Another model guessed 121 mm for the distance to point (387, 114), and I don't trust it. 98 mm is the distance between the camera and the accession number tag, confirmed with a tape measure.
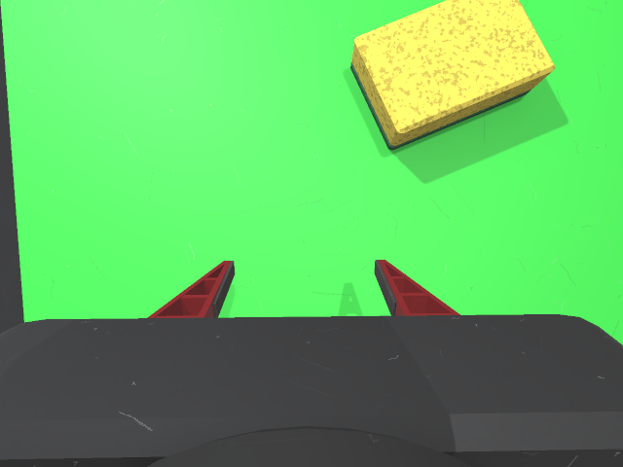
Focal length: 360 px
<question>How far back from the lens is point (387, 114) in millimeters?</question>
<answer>185</answer>
